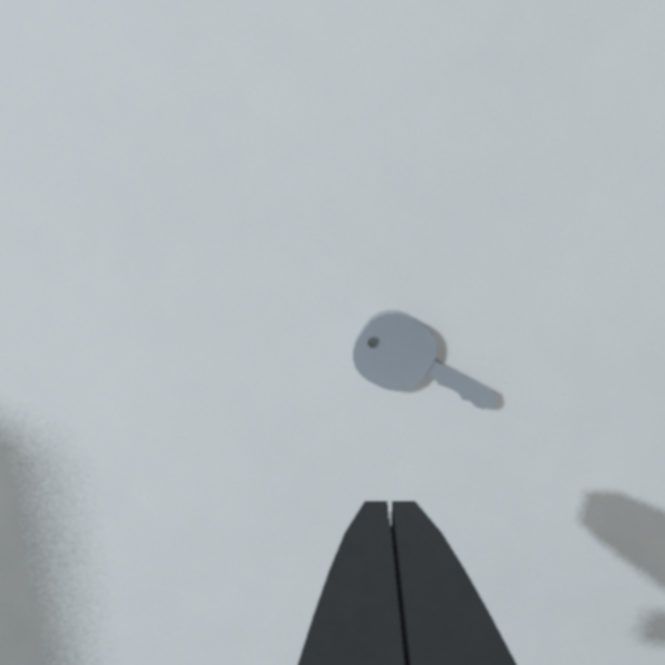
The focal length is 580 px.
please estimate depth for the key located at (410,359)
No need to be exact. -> 7 inches
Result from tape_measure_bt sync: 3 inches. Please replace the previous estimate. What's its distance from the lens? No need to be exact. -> 3 inches
